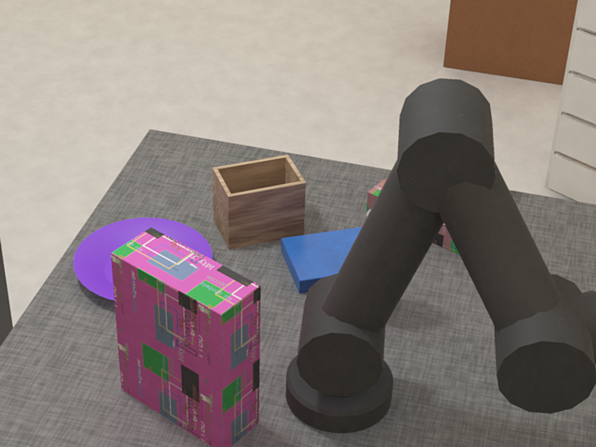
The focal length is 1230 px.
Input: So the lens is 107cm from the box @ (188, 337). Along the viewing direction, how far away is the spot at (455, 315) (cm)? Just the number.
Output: 129
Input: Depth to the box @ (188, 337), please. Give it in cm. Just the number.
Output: 107
